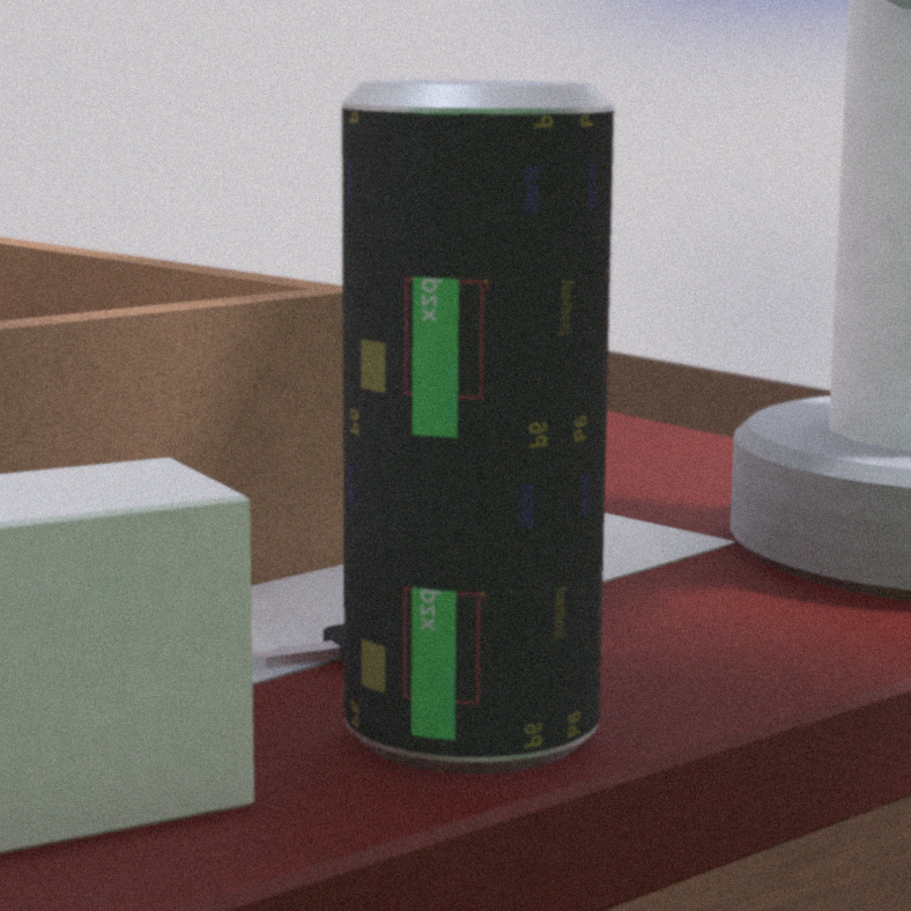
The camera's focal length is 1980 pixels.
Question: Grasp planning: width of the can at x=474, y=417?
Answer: 51 millimeters

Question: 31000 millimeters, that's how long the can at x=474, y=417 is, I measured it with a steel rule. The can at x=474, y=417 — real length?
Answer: About 133 millimeters, going by the photo. Is 31000 millimeters a typo?

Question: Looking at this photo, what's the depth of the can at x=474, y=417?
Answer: 373 millimeters

